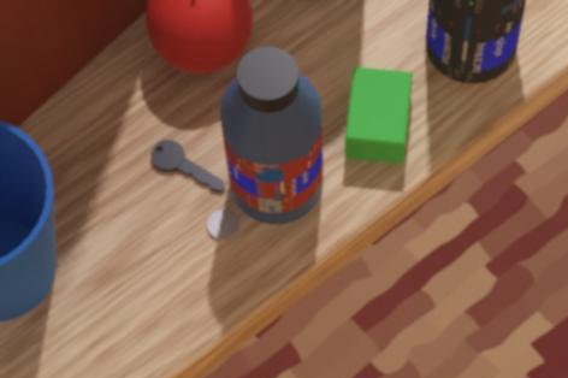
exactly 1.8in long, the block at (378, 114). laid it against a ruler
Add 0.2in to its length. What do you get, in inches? 2in
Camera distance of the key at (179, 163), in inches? 31.8in
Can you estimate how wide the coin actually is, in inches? 0.6in
